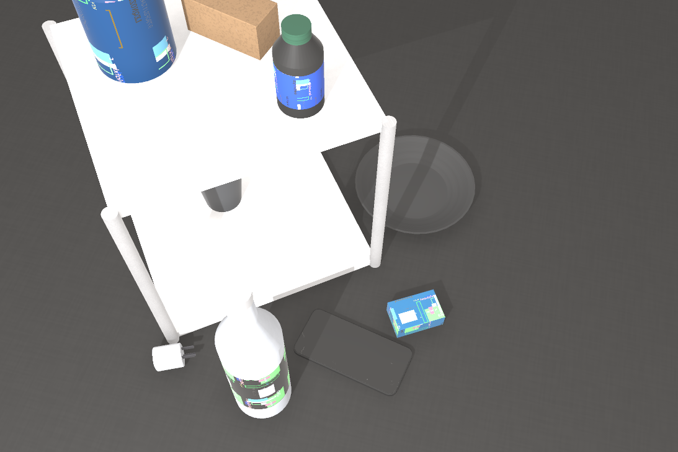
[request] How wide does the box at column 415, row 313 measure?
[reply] 5.1 centimetres
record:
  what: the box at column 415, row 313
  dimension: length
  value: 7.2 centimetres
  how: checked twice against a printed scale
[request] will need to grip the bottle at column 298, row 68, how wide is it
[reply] 5 centimetres
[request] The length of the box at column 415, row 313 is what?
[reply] 7.2 centimetres
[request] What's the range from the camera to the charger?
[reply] 94 centimetres
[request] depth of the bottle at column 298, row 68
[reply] 71.2 centimetres
